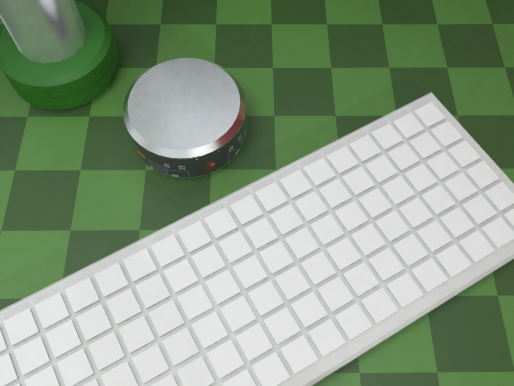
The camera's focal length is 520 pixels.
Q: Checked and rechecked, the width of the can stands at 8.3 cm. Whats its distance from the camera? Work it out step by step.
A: Real span = 8.3 cm (your figure)
Opposite edges: (123, 117), (246, 117)
Apparent span = 246 - 123 = 123 px
Distance = focal length · real span / apparent span = 520 · 8.3 / 123 = 35.1 cm
